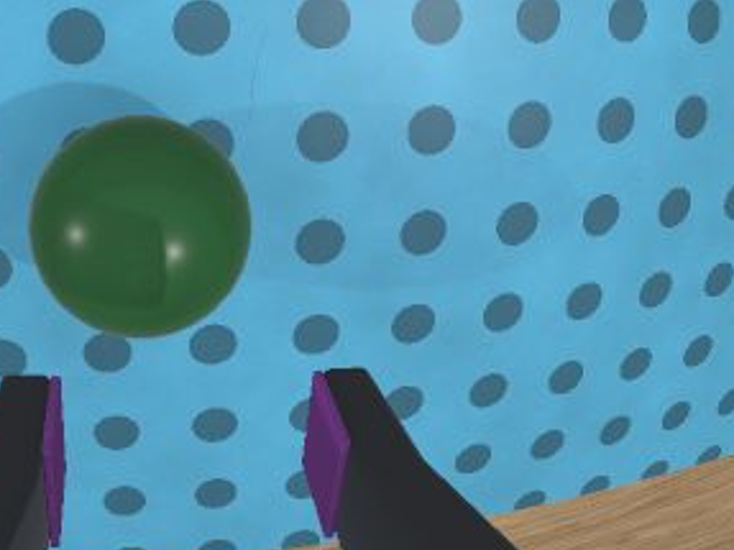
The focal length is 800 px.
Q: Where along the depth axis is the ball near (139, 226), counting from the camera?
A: Its depth is about 16.7 cm.
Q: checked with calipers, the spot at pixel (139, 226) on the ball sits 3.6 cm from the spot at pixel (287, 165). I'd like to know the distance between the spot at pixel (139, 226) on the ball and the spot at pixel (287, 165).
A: Straight line: 3.6 cm.
